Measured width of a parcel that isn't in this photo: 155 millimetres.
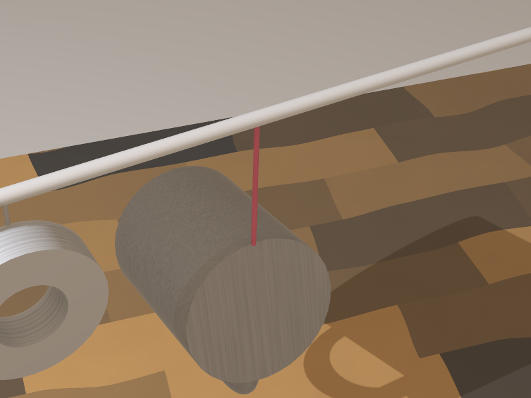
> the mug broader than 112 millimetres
No
